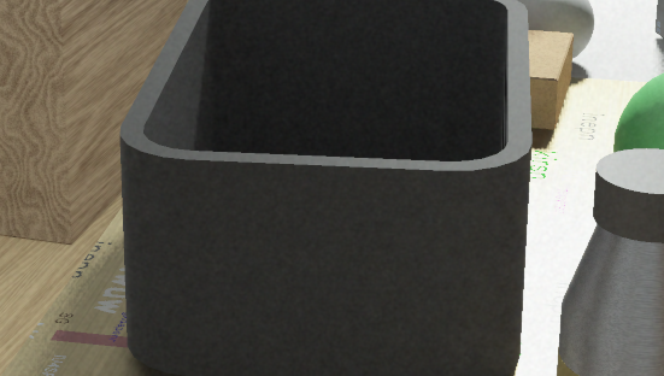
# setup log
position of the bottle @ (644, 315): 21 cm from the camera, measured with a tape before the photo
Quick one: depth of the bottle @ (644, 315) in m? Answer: 0.21
